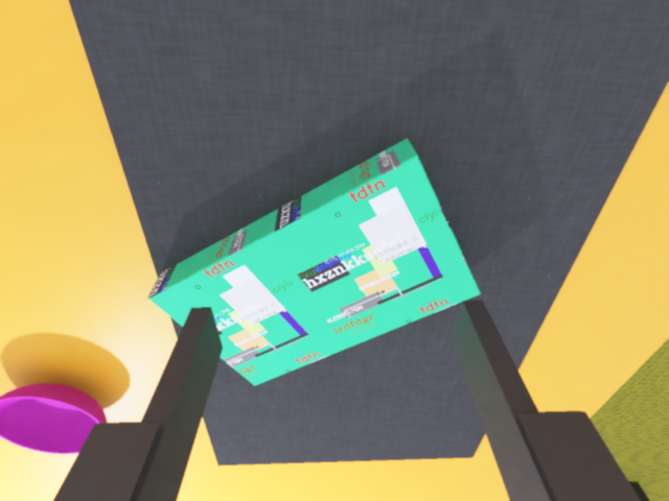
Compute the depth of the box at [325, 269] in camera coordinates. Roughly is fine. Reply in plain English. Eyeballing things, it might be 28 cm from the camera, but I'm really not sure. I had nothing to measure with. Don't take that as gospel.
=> Roughly 25 cm.
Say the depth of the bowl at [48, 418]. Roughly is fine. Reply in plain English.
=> Close to 37 cm.
